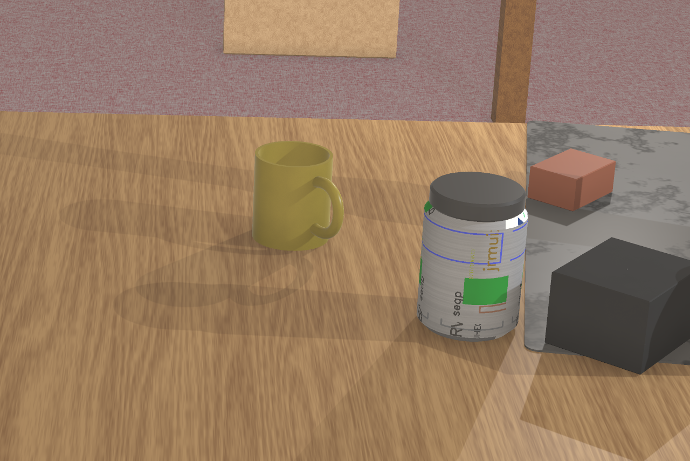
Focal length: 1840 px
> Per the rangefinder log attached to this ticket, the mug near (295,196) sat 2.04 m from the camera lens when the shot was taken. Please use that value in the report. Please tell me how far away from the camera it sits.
2.04 m.
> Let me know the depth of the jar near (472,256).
1.82 m.
